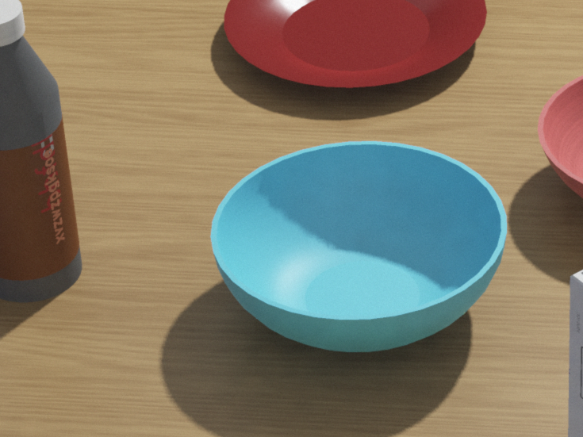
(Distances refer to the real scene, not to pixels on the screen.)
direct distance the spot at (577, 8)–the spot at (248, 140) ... 24cm
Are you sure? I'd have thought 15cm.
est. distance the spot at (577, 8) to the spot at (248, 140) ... 24cm
